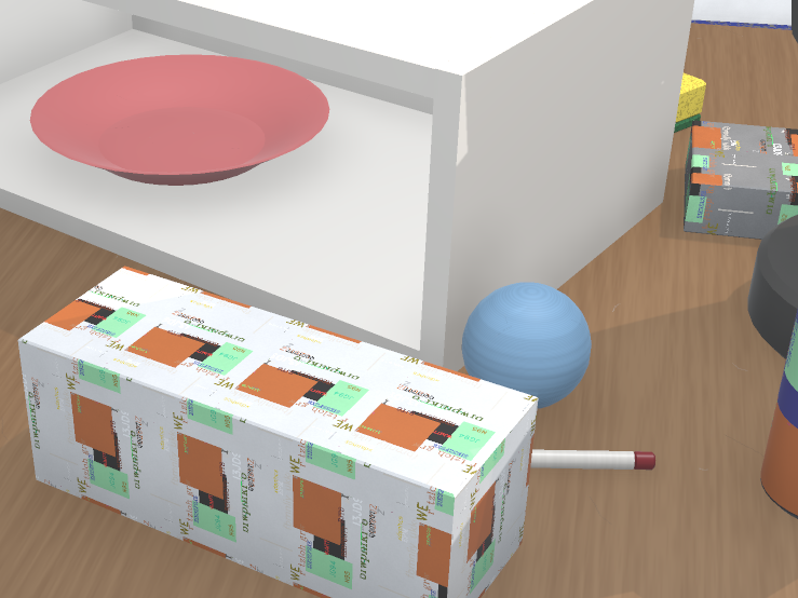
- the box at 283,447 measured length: 20.7cm
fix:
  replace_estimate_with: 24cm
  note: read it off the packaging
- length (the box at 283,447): 24cm
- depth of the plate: 102.3cm
